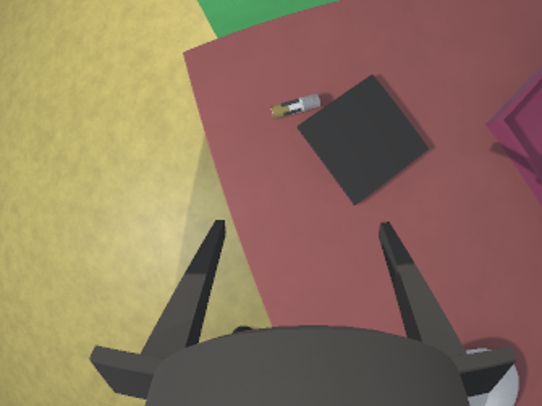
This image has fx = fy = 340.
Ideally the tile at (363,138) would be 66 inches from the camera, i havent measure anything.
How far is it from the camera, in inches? 13 inches
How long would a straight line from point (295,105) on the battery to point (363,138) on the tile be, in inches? 3 inches
